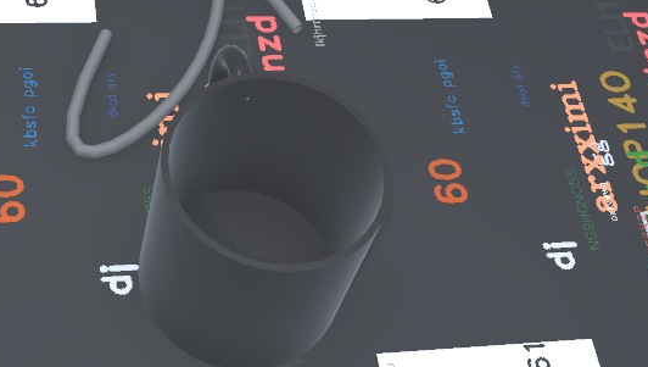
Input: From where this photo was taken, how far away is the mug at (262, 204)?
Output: 0.595 m.
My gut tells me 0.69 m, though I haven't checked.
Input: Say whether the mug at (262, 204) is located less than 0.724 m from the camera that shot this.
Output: Yes.
